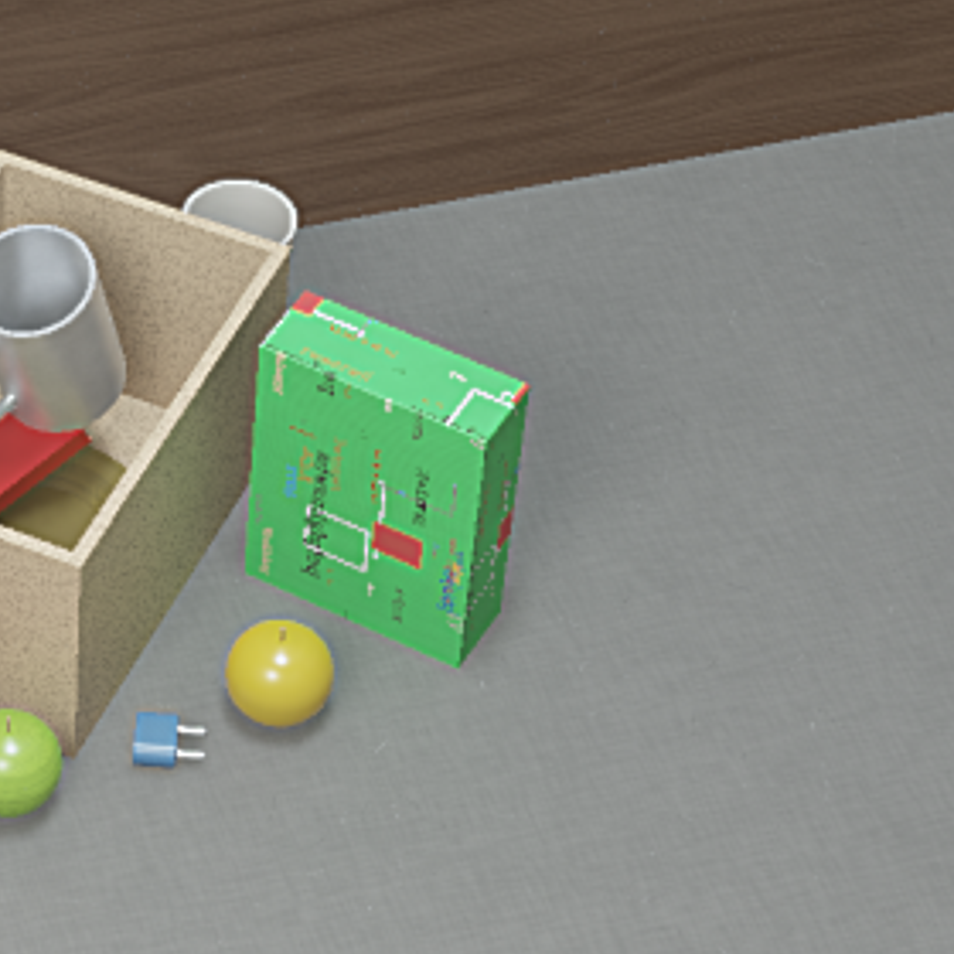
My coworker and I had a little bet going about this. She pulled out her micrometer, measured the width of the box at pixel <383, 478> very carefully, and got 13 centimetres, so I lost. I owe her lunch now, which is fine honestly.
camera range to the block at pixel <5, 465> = 218 centimetres.
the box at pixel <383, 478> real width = 13 centimetres.
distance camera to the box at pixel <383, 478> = 208 centimetres.
